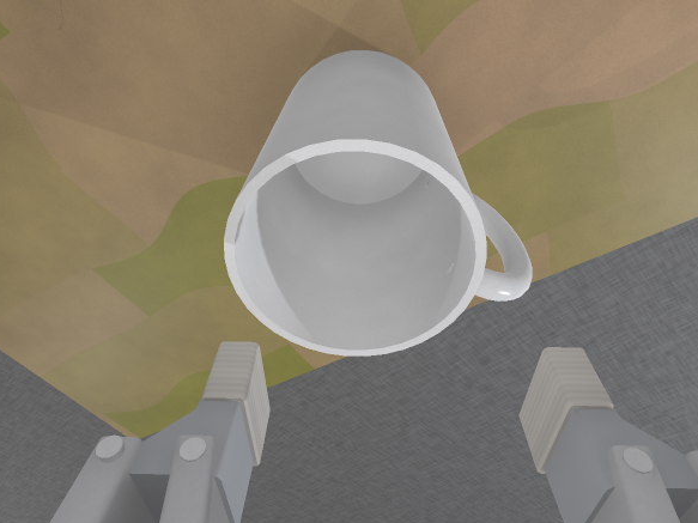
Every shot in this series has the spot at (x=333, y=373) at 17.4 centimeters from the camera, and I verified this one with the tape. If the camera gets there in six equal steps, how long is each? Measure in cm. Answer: That would be 2.9 centimeters.
